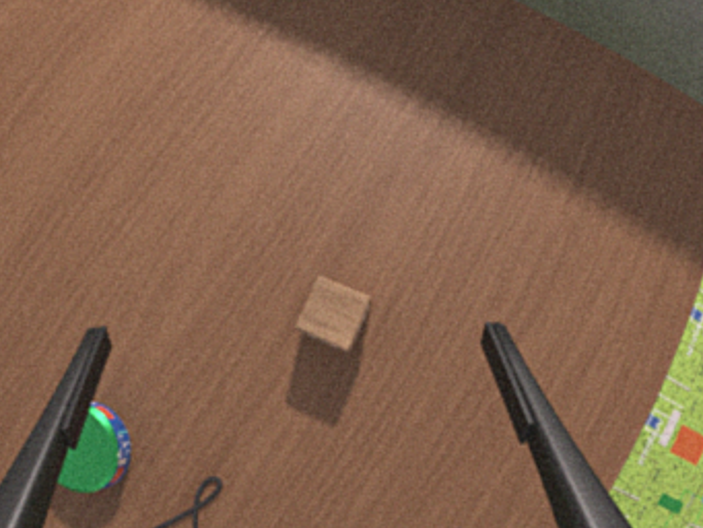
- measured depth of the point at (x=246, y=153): 49.9 centimetres
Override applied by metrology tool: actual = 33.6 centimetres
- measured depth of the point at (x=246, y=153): 33.6 centimetres
